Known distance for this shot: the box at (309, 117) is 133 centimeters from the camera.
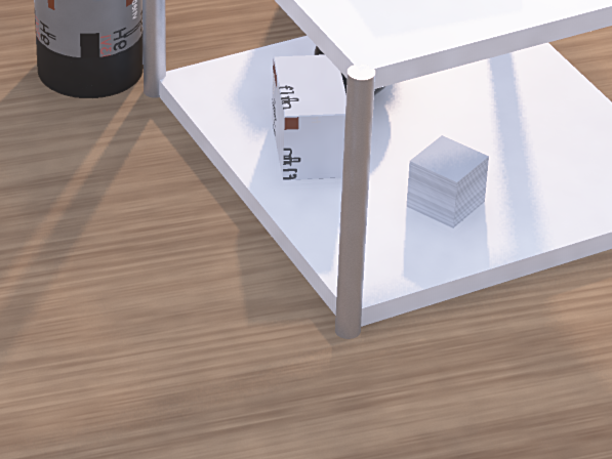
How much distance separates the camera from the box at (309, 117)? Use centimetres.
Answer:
133 centimeters
